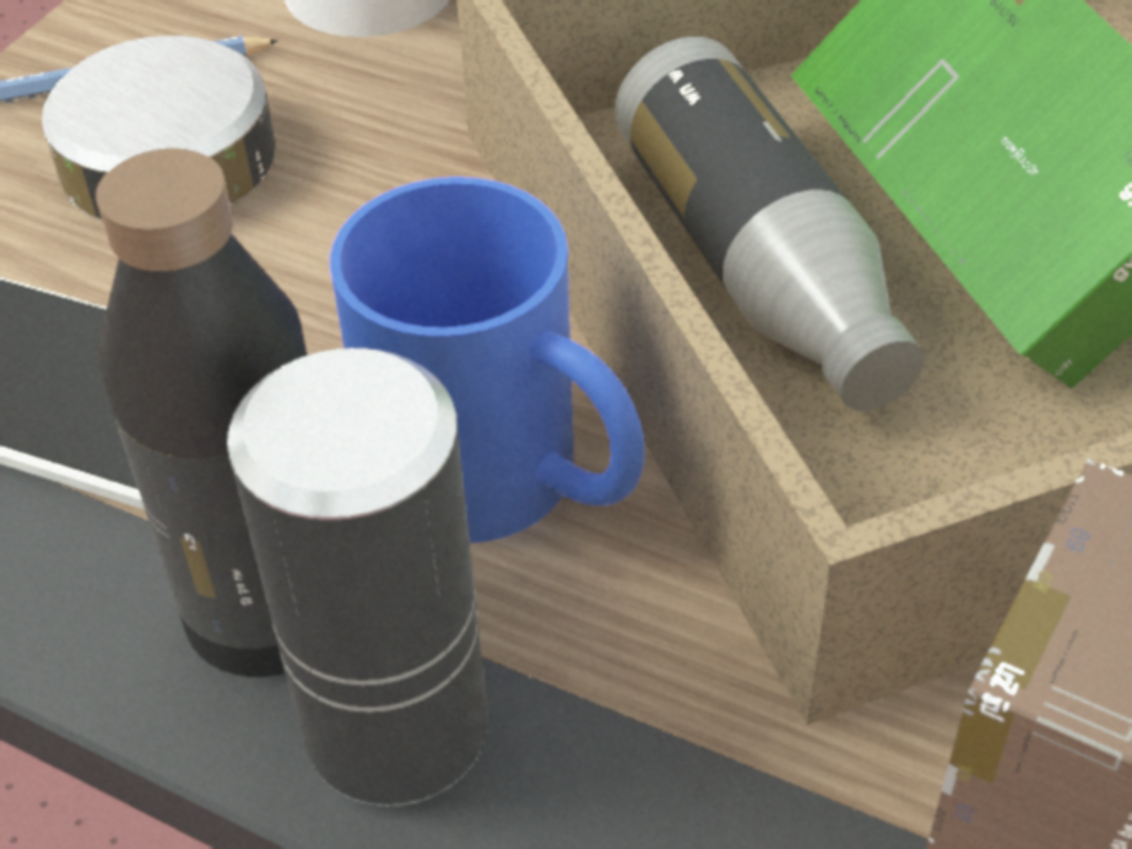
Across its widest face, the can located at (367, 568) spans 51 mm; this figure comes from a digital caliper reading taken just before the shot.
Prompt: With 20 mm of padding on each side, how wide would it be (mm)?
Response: 91

